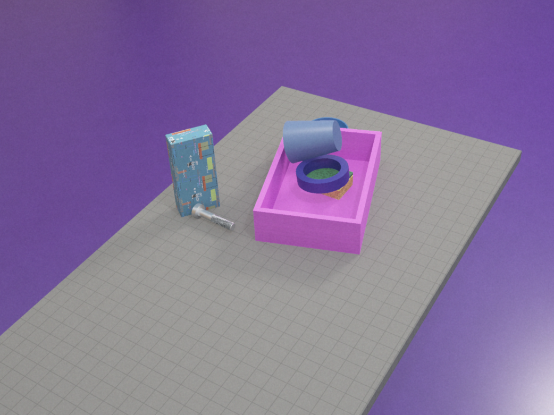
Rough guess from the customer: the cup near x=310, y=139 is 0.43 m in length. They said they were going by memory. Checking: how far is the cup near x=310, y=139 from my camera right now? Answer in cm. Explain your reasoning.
Real span ≈ 11.5 cm
Edges: (283, 142), (341, 141)
Span in pixels = sqrt((341 - 283)^2 + (142 - 141)^2) = 58 px
Focal length ≈ 770 px
Distance = focal length * real span / span in pixels = 770 * 11.5 / 58 = 152.7 cm
